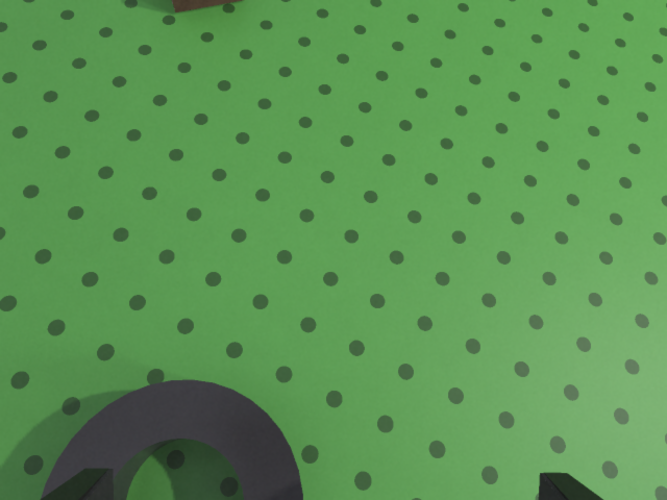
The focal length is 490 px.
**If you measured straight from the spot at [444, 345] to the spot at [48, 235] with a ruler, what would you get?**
5 in

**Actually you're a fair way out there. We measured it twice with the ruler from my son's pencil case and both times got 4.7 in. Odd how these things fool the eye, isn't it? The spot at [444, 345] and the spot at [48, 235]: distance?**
4.7 in

